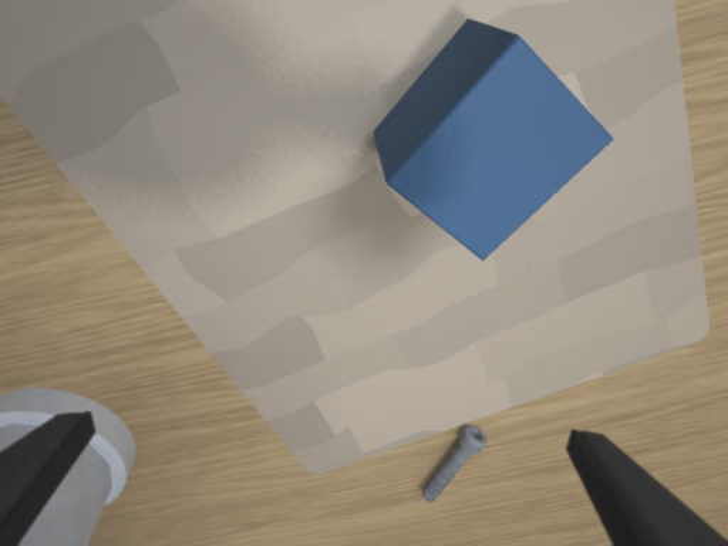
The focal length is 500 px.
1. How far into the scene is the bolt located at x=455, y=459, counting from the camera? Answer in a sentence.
I'd estimate 312 mm.
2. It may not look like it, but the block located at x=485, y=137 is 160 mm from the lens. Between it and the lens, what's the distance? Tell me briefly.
Based on your figure, 160 mm.
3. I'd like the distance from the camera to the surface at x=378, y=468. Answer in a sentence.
The camera is 341 mm from the surface at x=378, y=468.
